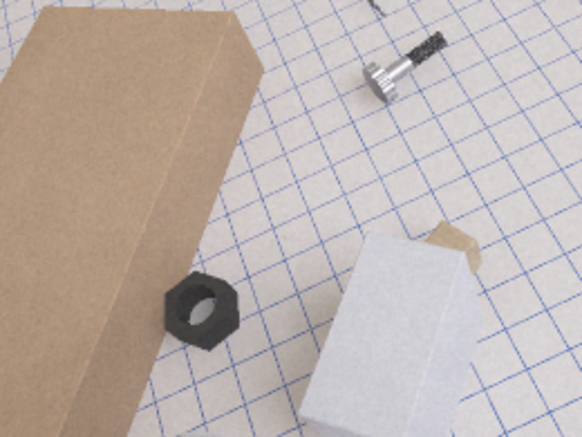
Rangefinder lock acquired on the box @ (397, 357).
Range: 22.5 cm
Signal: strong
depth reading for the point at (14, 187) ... 32.4 cm.
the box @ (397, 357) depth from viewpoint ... 22.5 cm.
